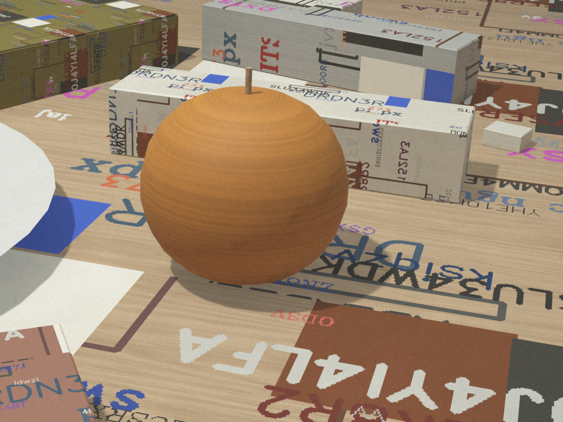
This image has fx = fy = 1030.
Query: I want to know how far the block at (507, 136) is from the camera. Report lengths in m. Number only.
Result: 0.572
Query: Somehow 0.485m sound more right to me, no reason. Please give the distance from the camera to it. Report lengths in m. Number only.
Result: 0.572
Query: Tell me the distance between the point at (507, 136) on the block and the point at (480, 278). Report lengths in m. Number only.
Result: 0.163
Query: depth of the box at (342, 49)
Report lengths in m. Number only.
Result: 0.657
